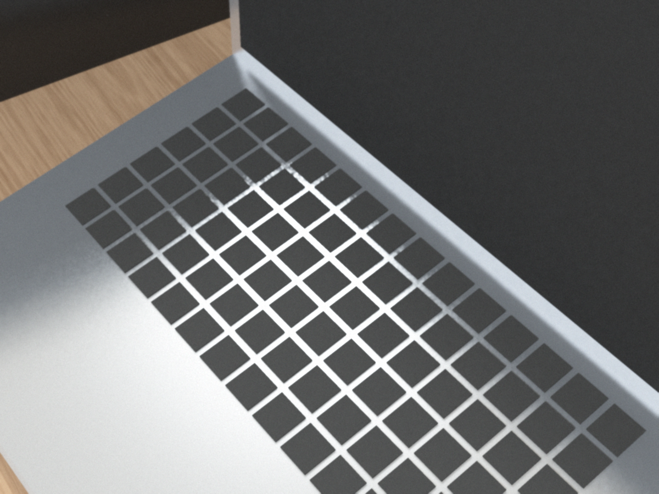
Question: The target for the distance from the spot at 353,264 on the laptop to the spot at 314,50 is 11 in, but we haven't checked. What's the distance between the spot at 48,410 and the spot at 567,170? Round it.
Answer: 9 in

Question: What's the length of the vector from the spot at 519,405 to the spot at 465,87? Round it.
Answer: 5 in

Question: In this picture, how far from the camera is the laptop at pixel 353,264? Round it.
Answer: 18 in

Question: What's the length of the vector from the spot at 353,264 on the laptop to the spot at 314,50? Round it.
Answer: 4 in

